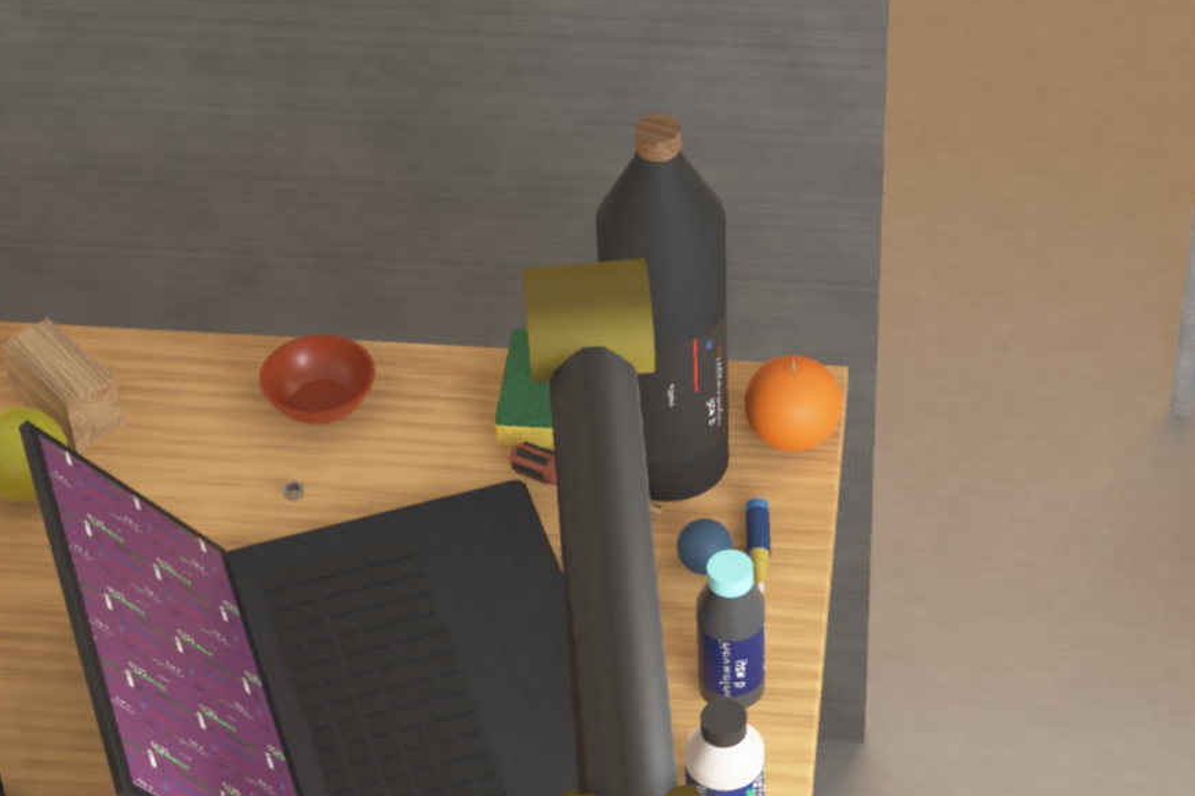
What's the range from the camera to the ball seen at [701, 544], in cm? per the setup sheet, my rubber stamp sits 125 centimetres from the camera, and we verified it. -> About 223 centimetres
